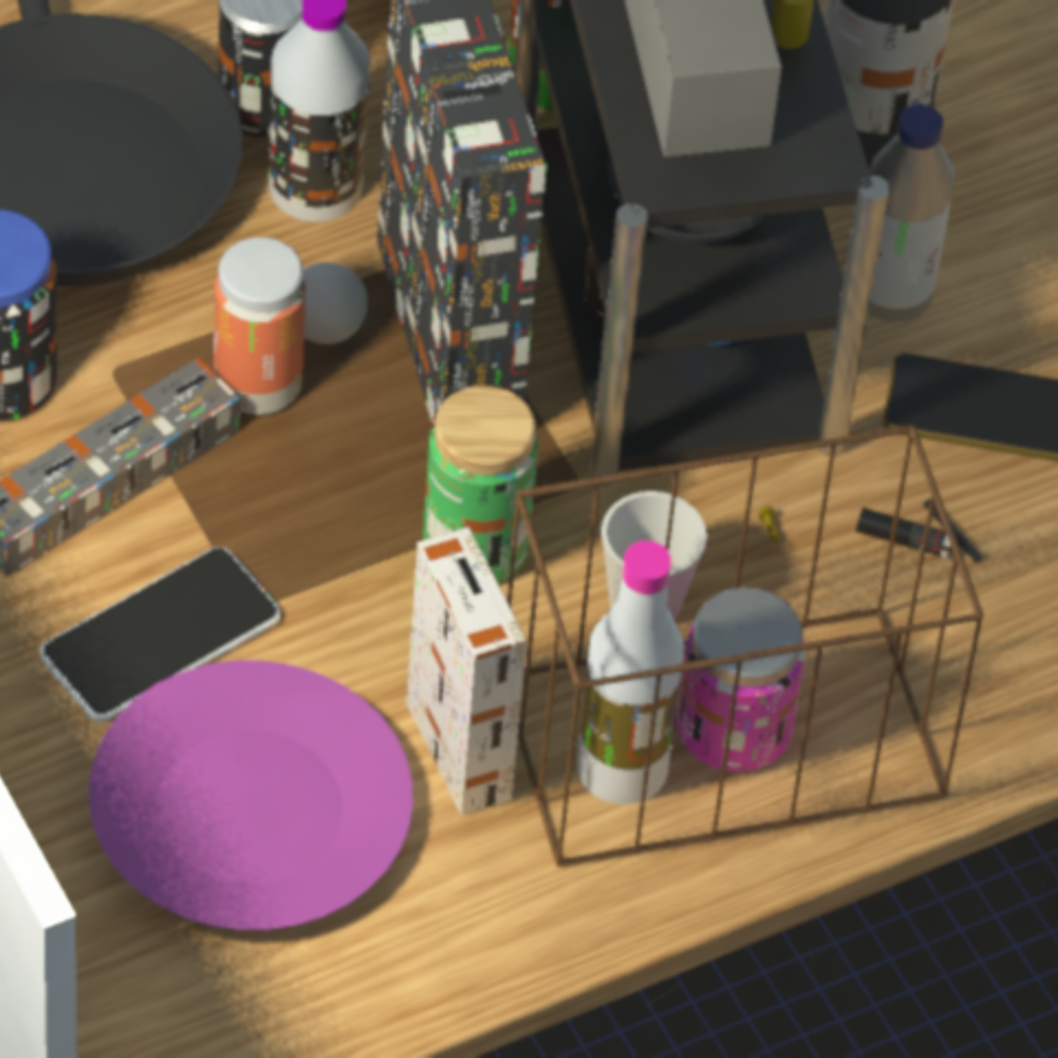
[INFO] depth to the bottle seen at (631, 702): 3.77 meters
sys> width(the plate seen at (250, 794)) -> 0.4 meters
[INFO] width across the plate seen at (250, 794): 0.4 meters
